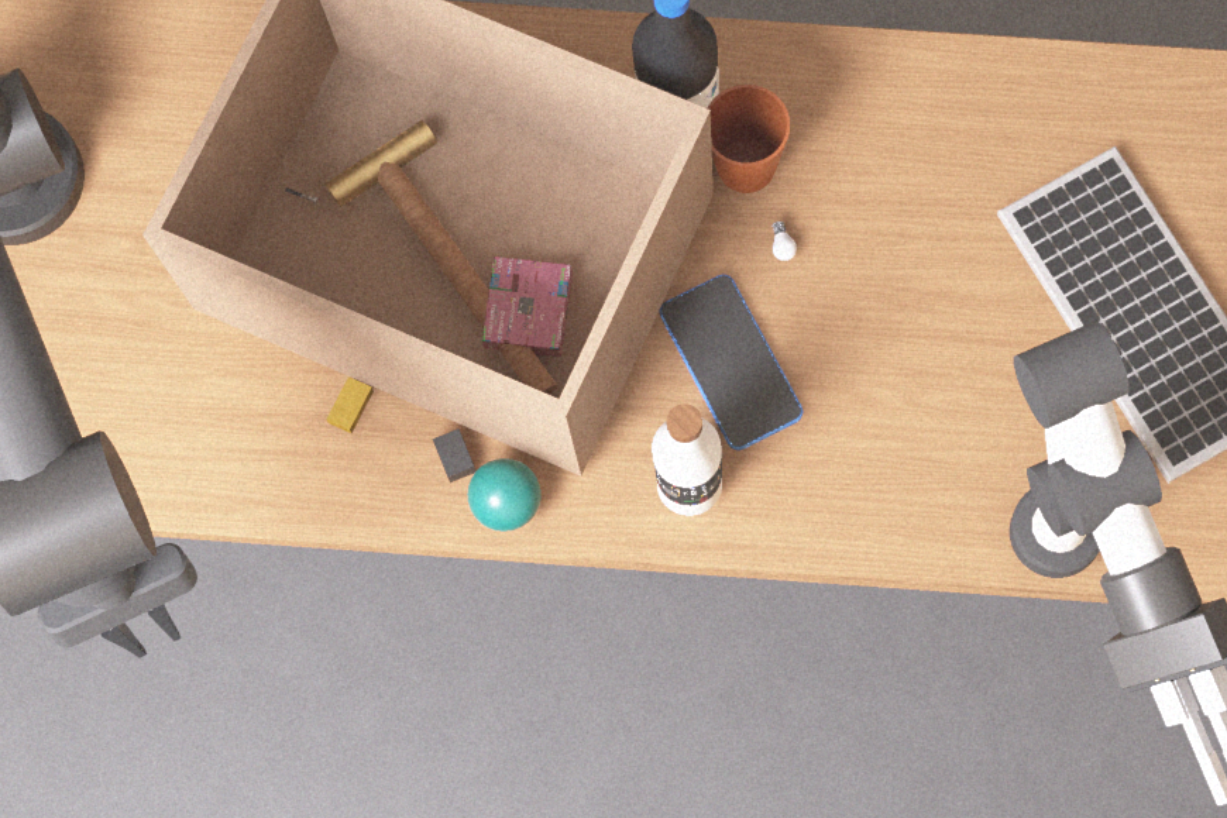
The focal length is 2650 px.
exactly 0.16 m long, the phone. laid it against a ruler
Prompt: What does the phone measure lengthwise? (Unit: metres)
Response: 0.16 m

